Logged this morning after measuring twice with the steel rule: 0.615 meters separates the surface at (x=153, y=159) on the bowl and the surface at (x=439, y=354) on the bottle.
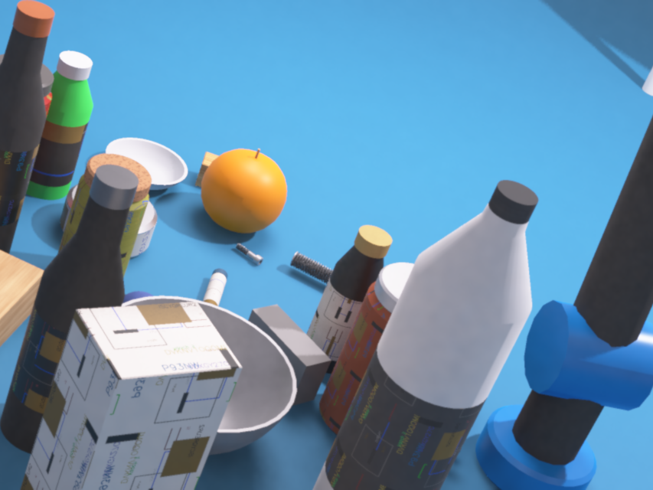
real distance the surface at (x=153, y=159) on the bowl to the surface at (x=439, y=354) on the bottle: 0.615 meters
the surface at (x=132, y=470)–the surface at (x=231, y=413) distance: 0.254 meters
